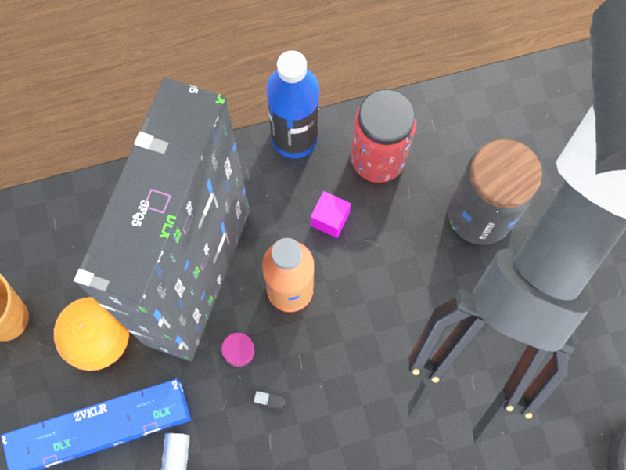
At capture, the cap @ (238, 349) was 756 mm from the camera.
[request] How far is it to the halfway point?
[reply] 378 mm.
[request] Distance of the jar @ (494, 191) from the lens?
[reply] 695 mm.
